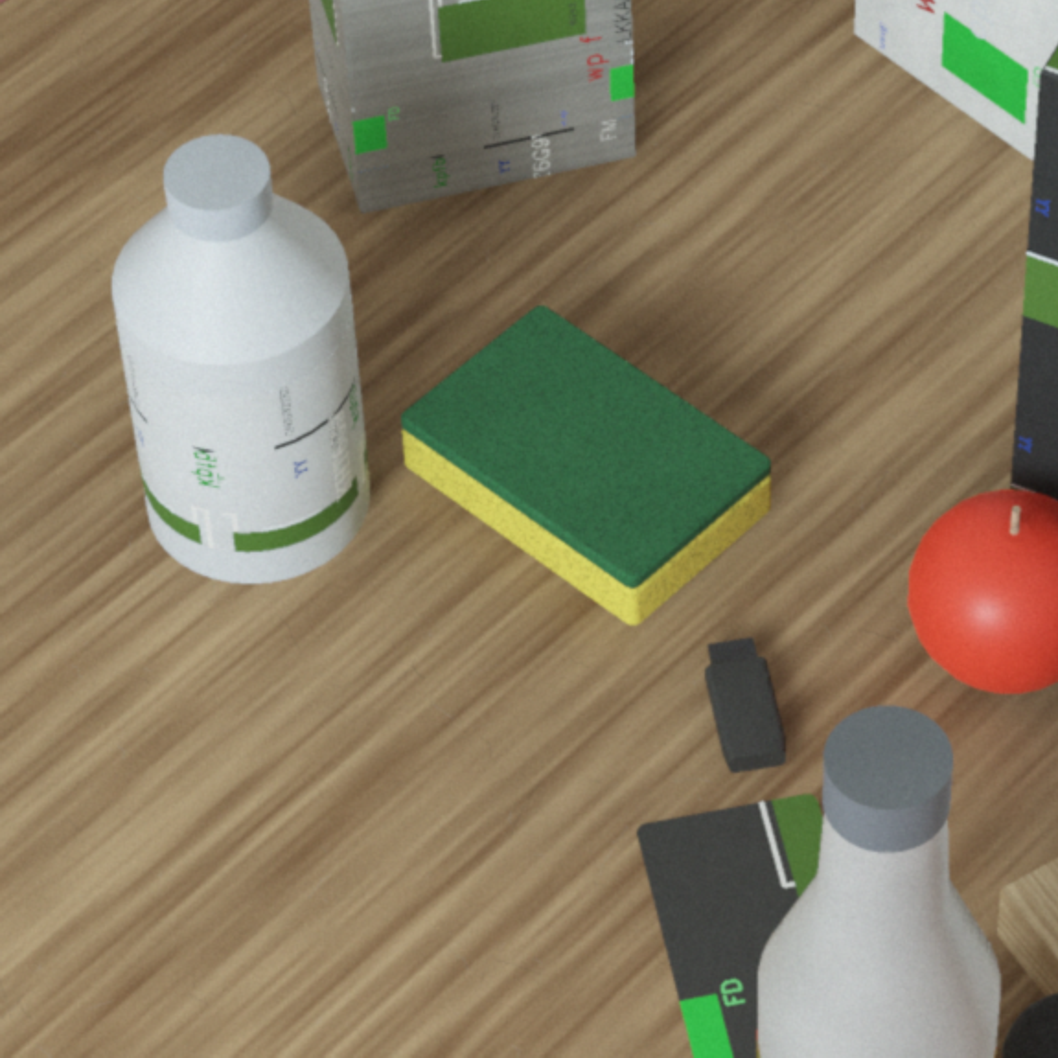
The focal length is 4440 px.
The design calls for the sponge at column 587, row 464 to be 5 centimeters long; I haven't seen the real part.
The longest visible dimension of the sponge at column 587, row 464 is 10 centimeters.
